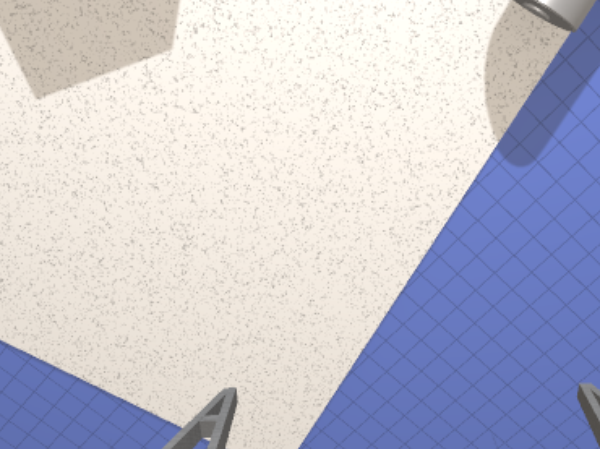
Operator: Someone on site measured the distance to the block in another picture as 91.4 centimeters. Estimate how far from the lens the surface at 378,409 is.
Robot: About 30.6 centimeters.
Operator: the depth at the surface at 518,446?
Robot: Looks like 30.3 centimeters.
